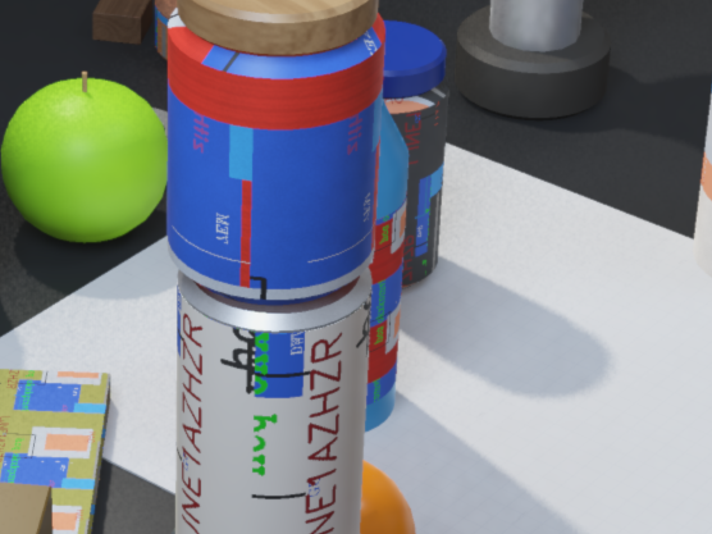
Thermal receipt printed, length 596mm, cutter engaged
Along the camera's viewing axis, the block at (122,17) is 1579mm out.
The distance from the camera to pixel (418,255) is 1361mm.
